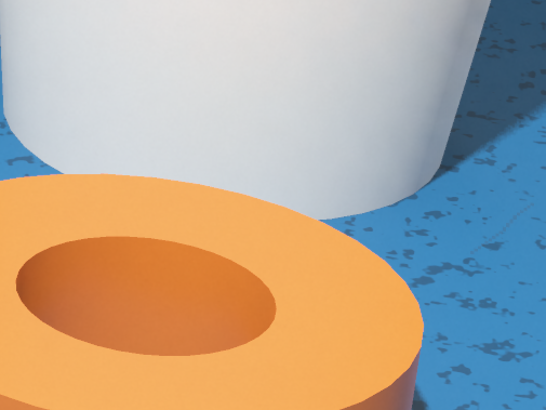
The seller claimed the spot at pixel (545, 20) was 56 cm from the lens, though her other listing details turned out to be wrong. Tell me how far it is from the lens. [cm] About 69 cm.
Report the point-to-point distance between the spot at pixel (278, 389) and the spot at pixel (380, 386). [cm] About 1.3 cm.
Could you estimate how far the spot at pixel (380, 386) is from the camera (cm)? About 53 cm.
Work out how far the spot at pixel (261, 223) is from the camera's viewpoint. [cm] About 56.7 cm.
